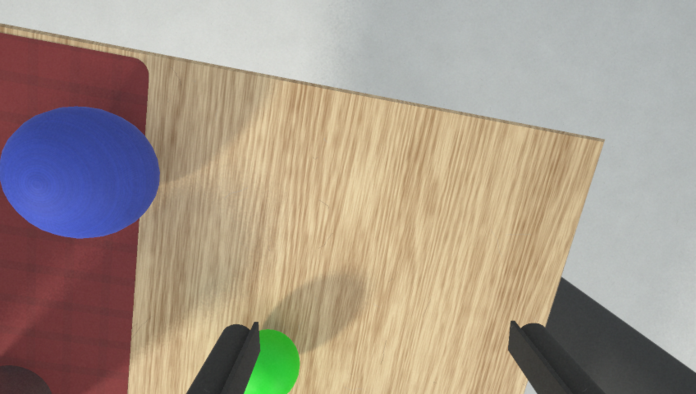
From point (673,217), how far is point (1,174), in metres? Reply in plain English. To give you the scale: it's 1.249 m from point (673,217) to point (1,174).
1.249 m

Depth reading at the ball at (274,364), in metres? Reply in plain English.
It's 0.217 m away.

